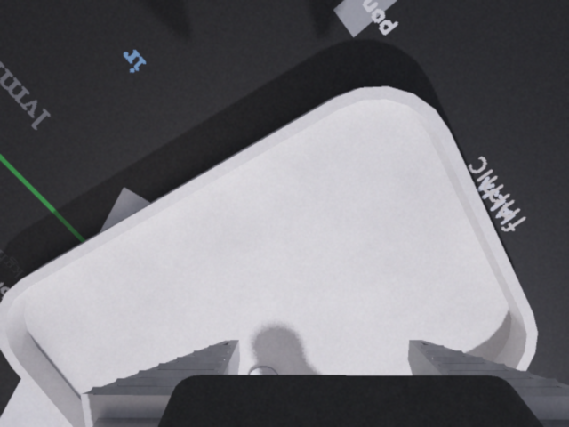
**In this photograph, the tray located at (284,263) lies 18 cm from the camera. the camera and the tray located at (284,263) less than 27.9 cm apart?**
yes

